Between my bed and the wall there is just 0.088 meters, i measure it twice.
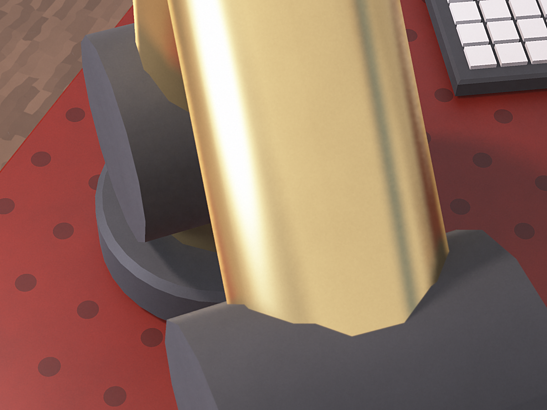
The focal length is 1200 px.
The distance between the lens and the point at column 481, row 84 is 0.713 meters.
